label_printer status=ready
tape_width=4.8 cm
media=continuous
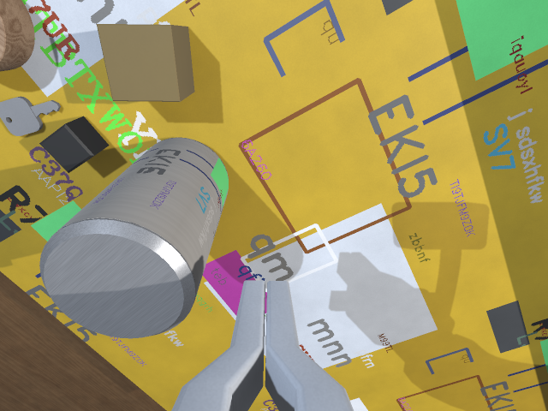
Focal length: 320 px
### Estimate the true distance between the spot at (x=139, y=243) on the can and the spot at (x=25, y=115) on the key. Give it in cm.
I get 16.9 centimetres.

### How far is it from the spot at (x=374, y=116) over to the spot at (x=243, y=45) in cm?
Straight line: 9.9 centimetres.

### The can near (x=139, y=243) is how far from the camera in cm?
Its depth is about 12.5 centimetres.

